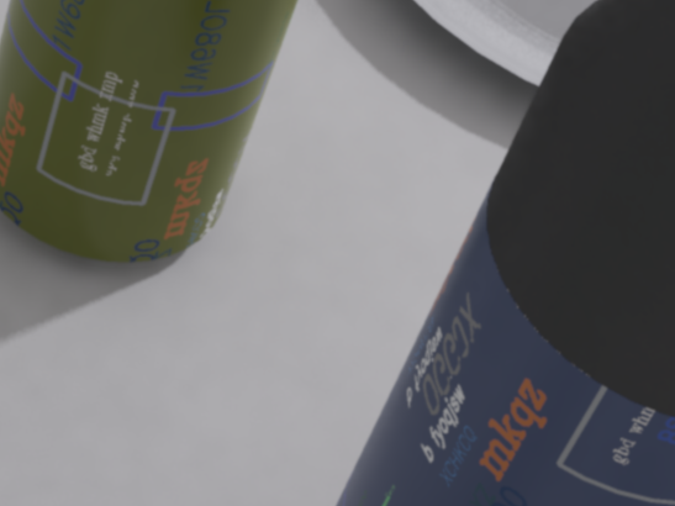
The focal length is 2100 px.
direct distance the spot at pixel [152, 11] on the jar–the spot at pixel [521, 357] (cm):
15
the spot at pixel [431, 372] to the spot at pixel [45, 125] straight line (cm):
16
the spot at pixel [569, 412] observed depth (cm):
37
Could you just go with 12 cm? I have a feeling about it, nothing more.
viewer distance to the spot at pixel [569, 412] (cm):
37
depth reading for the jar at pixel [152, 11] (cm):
48
